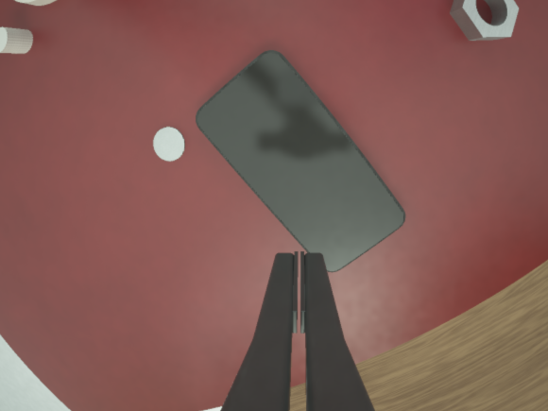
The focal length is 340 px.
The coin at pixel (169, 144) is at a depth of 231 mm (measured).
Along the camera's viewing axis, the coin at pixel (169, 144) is 231 mm out.
